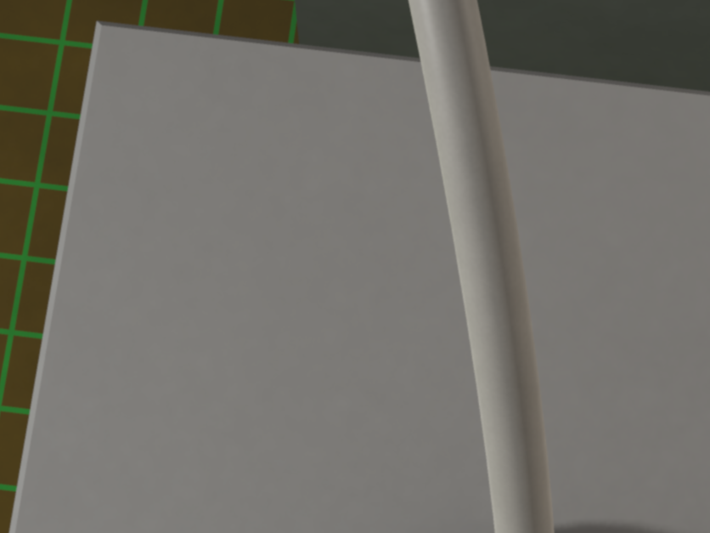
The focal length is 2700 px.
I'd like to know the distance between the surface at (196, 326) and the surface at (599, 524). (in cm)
12.5 cm
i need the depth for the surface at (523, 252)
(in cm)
76.1 cm or so.
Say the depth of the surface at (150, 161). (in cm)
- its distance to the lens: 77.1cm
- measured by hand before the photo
77.1 cm.
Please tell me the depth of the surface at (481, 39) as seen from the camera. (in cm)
45.9 cm.
